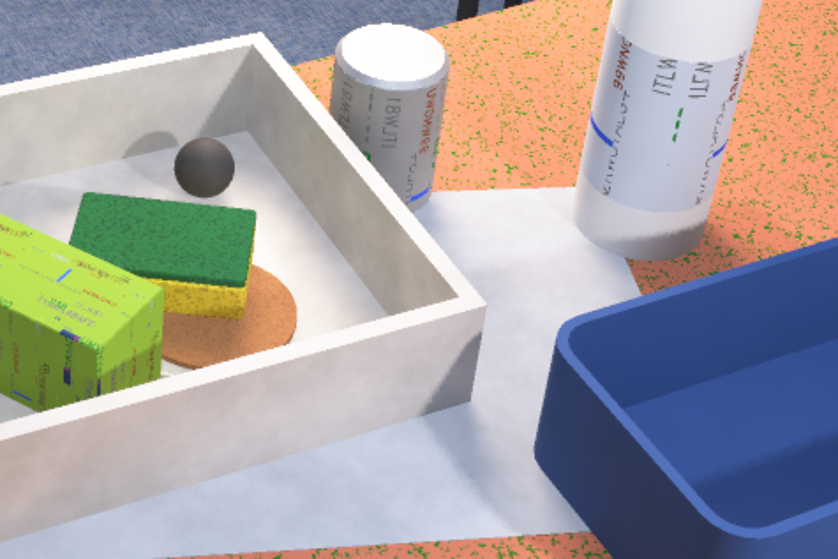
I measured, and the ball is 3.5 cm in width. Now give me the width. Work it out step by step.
True span = 3.5 cm (given)
So the width is 3.5 cm.
